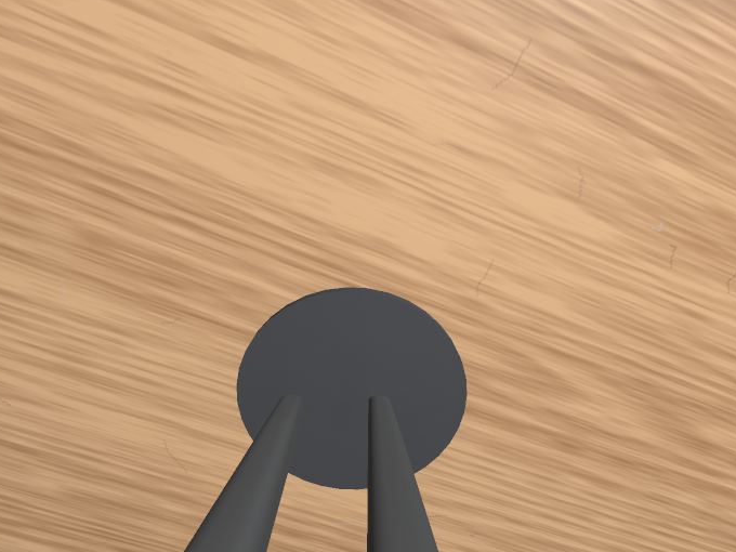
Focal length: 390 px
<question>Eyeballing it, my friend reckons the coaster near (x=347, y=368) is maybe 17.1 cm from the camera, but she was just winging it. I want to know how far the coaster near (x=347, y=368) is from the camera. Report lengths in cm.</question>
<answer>15.2 cm</answer>
